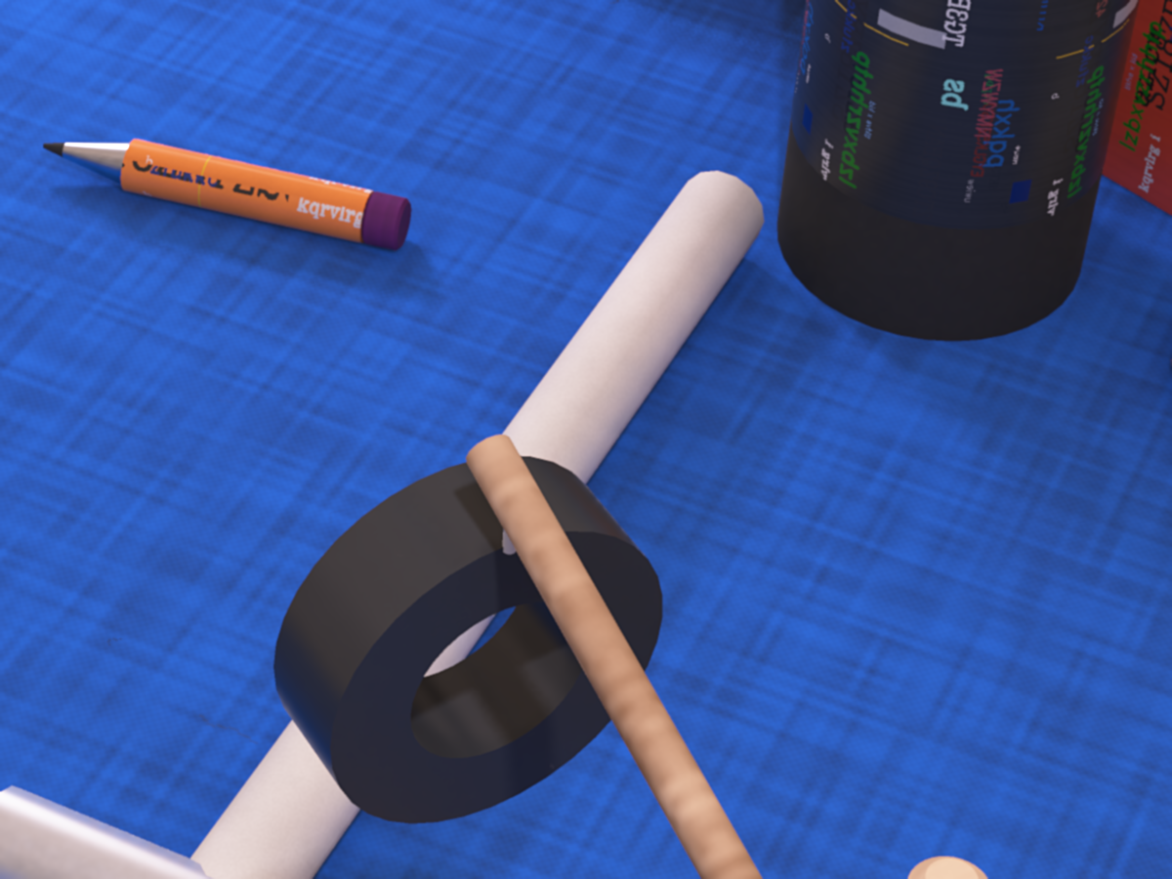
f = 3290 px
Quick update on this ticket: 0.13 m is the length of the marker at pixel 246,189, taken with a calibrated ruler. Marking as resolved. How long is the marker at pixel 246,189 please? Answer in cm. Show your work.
Actual size = 13.0 cm (your figure)
No estimate is needed, so the answer is 13.0 cm.
